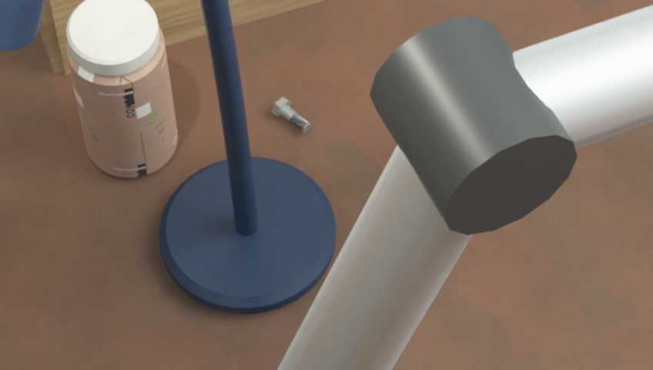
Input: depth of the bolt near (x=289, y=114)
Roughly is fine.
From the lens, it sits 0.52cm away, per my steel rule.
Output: I think there's been a mix-up: it looks like 133cm, not 0.52cm.
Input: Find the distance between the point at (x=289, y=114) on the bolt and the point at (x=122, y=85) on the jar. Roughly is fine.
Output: 14cm
